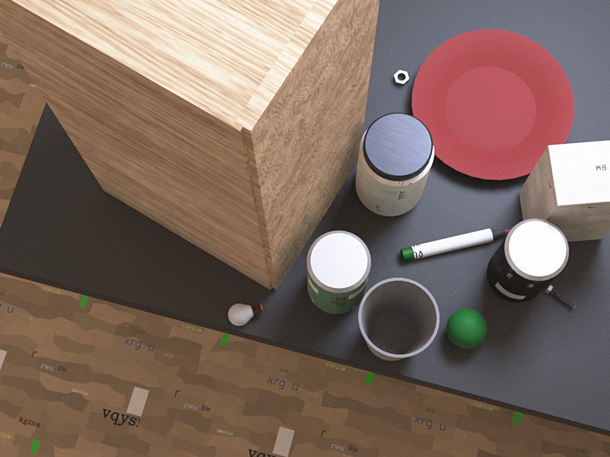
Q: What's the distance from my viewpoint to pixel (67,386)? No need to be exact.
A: Approximately 180 centimetres.
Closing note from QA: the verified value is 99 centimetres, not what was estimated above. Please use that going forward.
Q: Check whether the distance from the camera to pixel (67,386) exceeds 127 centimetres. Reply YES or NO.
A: NO
